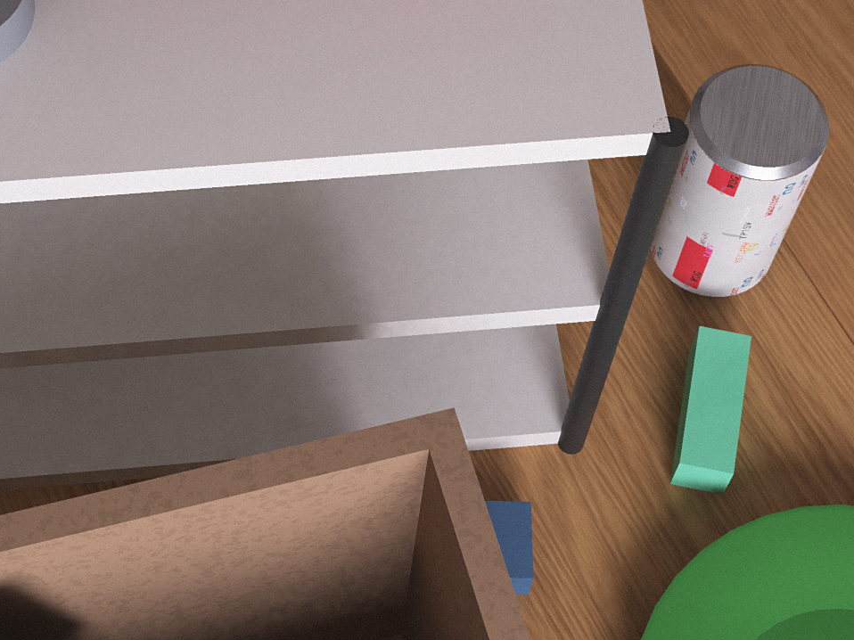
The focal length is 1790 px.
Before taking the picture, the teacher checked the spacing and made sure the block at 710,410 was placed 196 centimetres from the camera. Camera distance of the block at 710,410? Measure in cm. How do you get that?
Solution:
Depth = 196.0 cm, as given
Answer: 196.0 cm
